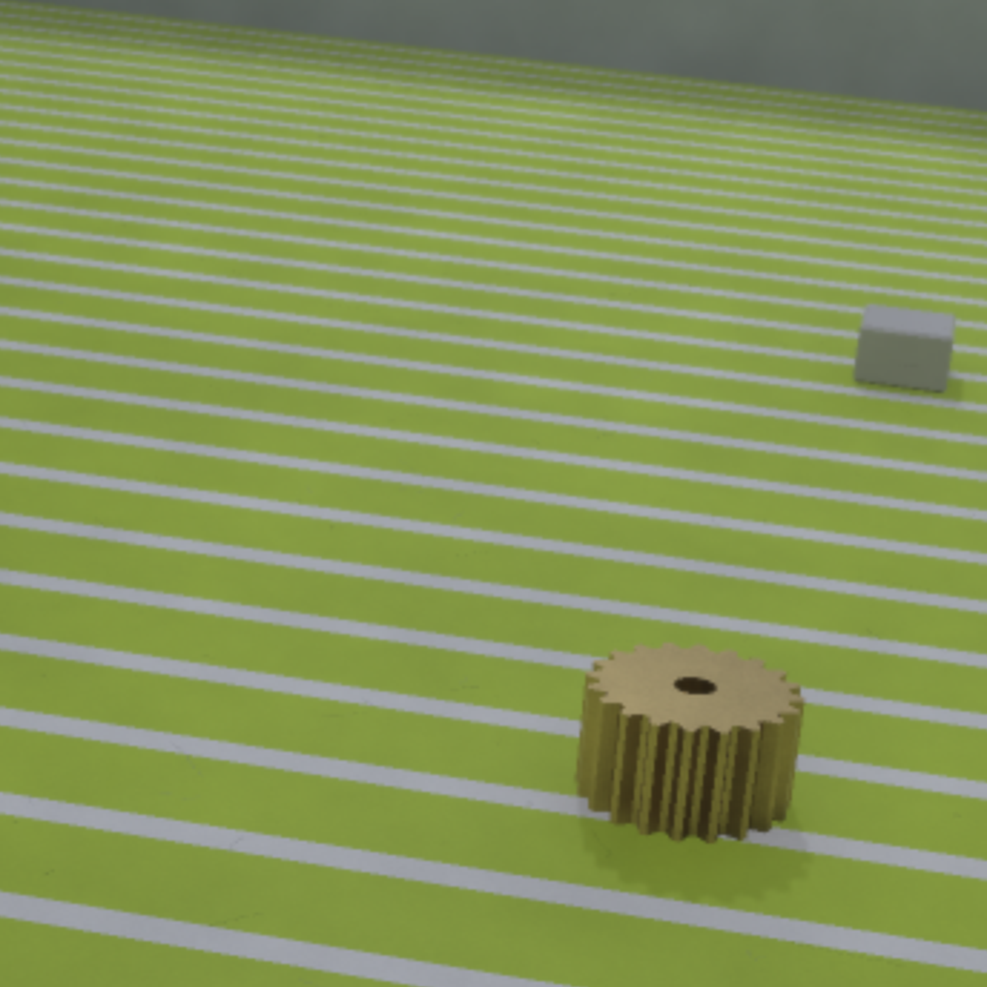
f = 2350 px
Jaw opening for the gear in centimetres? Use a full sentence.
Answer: Measured across, the gear comes to 3.4 centimetres.
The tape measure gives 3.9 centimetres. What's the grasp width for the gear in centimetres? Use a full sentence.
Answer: The gear measures 3.9 centimetres across.
